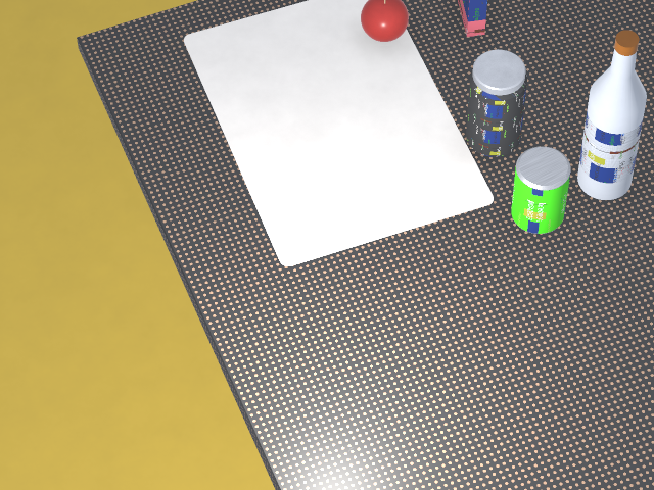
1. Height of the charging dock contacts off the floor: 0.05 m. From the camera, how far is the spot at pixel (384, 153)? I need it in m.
2.98
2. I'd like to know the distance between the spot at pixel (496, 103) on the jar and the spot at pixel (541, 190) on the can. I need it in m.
0.15
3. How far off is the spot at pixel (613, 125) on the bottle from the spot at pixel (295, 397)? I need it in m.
0.56
